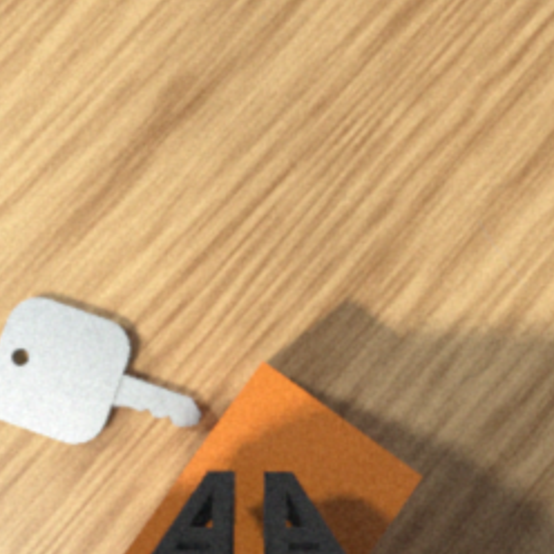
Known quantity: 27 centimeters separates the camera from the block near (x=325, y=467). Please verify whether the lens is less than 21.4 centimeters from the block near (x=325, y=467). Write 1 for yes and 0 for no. 0
